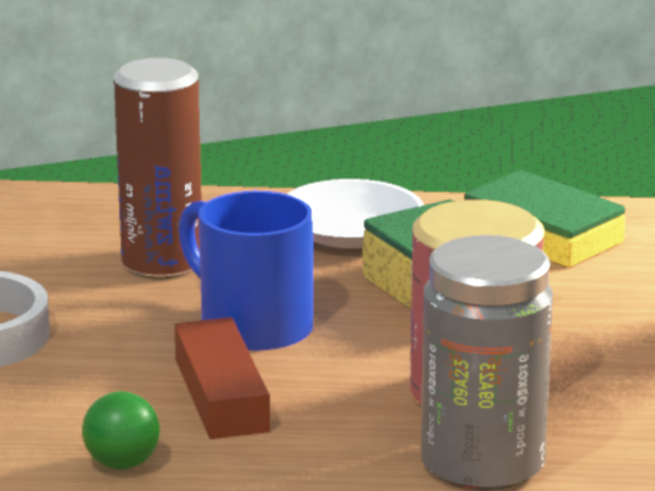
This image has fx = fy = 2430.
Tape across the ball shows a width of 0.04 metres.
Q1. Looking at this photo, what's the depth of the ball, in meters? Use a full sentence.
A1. The ball is at a depth of 1.28 metres.

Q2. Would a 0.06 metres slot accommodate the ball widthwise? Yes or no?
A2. Yes.

